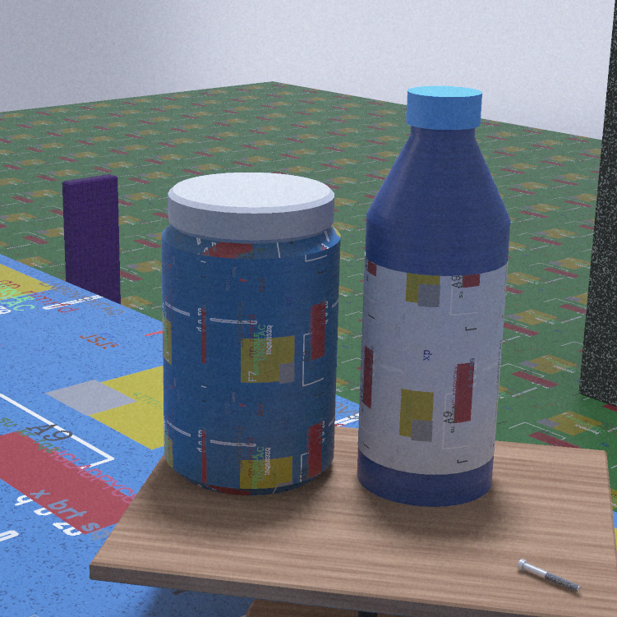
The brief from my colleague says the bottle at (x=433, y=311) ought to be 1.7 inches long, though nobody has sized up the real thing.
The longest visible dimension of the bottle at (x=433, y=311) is 6.9 inches.
